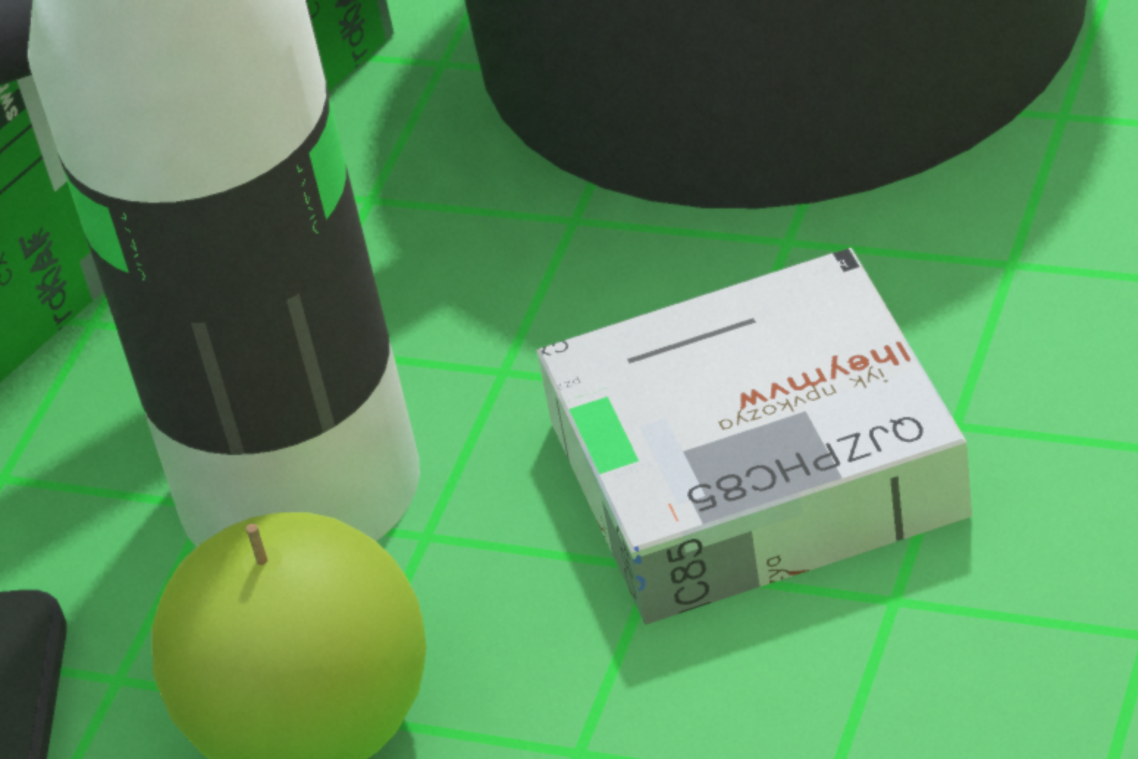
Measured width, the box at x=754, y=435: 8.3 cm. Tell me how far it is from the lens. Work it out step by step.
True size = 8.3 cm (given)
Edge pixels: (583, 489), (927, 376)
Size in the image = √((927 - 583)² + (489 - 376)²) = 362 px
Focal length ≈ 3260 px
Depth = focal length · true size / size in the image = 3260 · 8.3 / 362 = 74.7 cm
